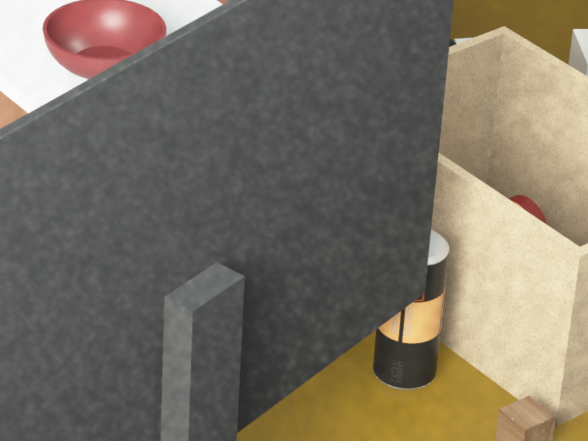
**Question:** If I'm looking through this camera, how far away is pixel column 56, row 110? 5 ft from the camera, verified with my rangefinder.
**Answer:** 5 ft

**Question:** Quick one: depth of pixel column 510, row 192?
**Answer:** 7.7 ft

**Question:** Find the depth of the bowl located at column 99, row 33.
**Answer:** 6.4 ft

